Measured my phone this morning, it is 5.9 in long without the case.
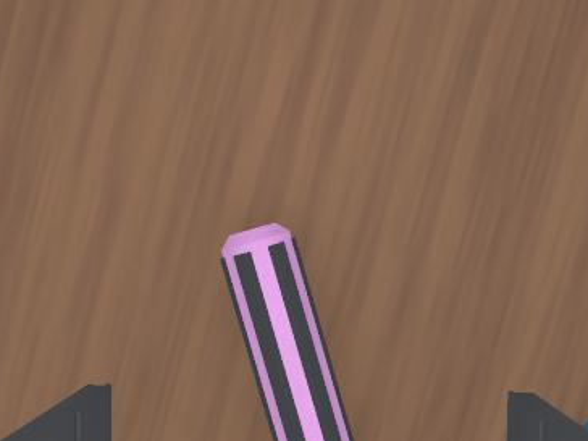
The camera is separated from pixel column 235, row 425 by 6.2 in.
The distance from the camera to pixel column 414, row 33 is 6 in.
